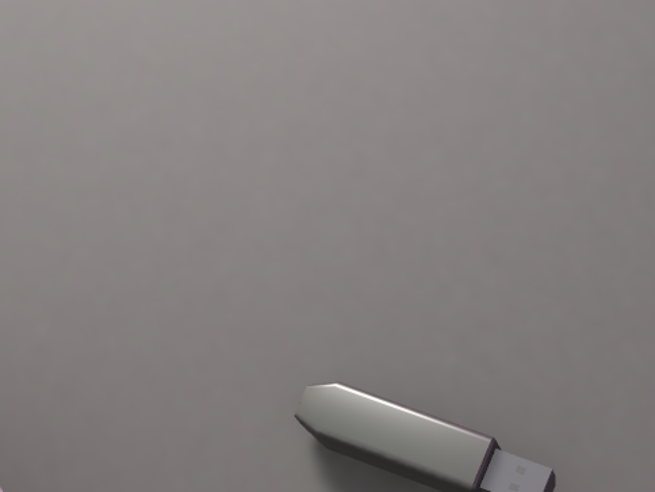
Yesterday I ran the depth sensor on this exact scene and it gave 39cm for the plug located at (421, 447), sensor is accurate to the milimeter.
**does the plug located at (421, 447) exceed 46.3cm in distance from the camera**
No

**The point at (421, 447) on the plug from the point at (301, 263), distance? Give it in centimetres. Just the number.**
5.3

